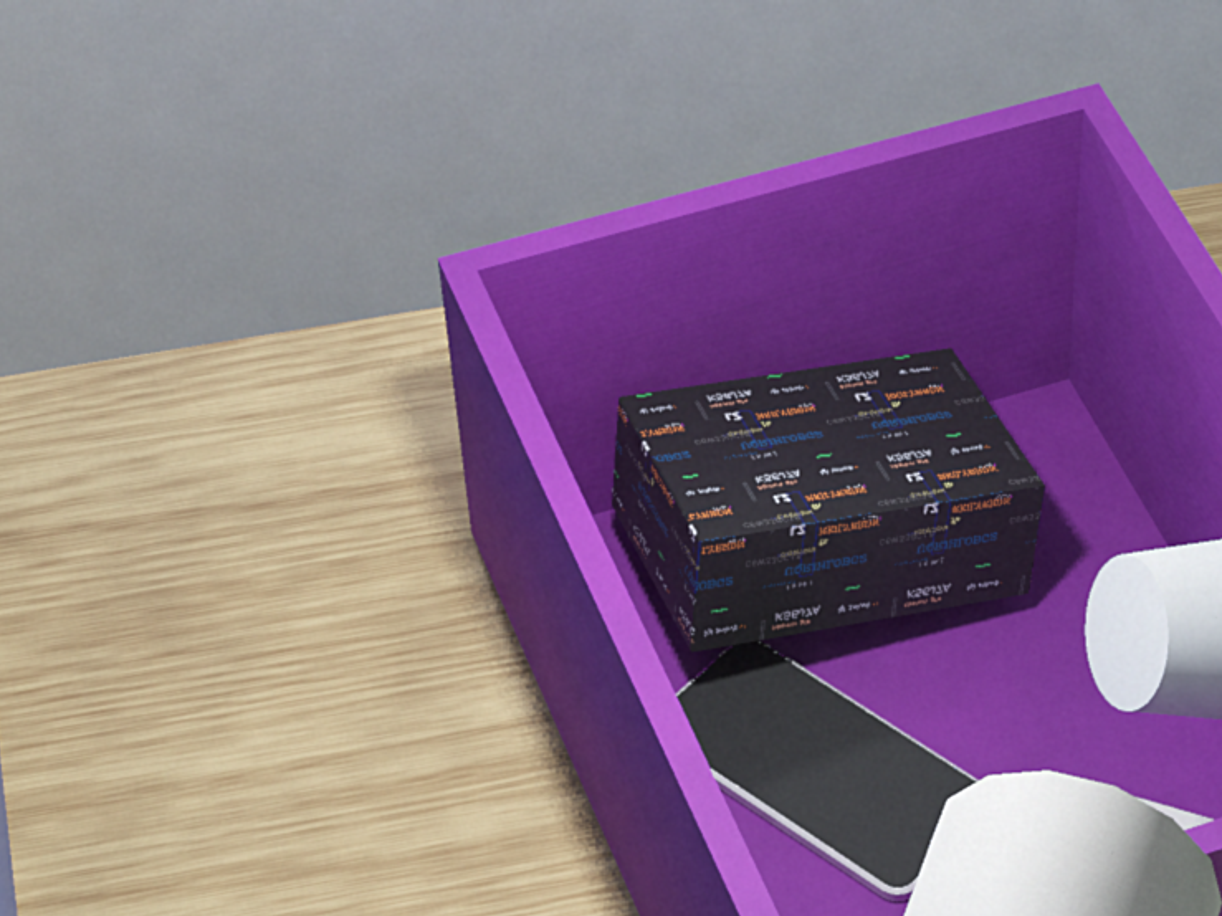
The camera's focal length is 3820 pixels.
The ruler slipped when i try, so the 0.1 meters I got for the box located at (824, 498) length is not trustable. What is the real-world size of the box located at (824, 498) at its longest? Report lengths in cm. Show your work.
Depth ≈ 164.9 cm
Opposite edges: (626, 528), (1033, 466)
Size in the image = √((1033 − 626)² + (528 − 466)²) = 412 px
True size = depth × size in the image / focal length = 164.9 × 412 / 3820 = 17.8 cm
